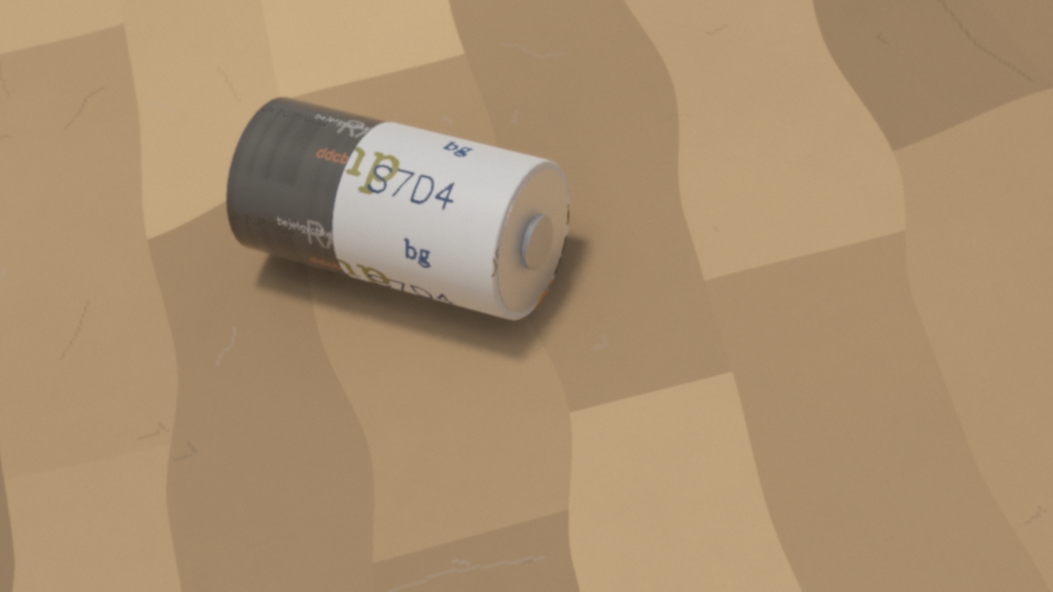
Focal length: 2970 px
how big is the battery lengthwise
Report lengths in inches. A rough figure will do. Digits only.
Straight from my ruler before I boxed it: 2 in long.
2

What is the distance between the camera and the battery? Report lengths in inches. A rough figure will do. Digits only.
17

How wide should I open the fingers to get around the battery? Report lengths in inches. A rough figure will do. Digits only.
1

